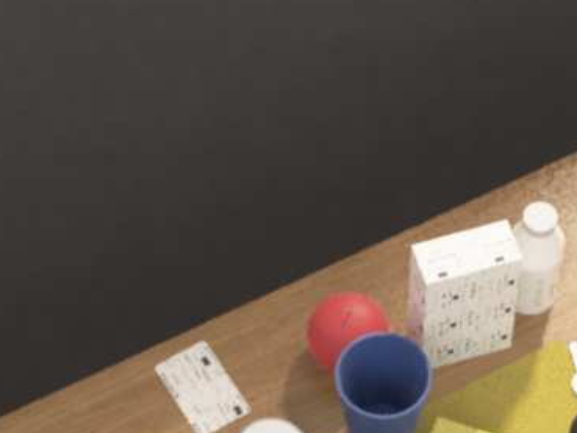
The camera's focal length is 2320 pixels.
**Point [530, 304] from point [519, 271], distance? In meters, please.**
0.13 metres.

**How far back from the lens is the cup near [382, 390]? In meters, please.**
2.11 metres.

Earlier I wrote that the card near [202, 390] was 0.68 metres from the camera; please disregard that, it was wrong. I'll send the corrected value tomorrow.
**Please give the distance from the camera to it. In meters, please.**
2.14 metres.

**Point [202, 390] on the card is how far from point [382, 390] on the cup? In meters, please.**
0.17 metres.

